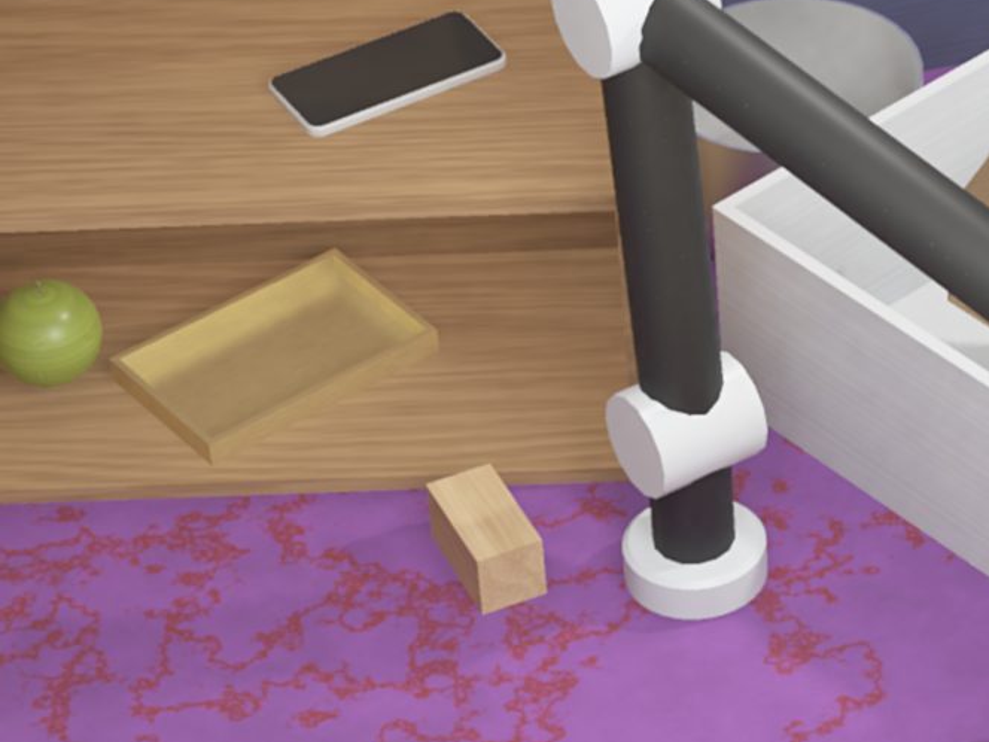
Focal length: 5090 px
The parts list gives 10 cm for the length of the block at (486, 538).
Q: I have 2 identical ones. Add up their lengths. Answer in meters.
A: 0.2 metres
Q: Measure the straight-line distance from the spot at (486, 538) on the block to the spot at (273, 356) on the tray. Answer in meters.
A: Around 0.29 metres
